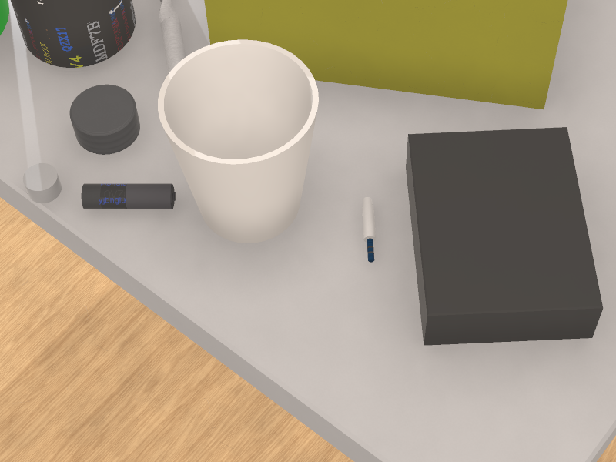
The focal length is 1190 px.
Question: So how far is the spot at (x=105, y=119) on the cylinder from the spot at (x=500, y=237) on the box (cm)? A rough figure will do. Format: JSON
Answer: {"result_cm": 23}

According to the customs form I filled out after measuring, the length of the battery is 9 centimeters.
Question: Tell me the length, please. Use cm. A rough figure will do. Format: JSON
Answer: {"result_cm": 9}

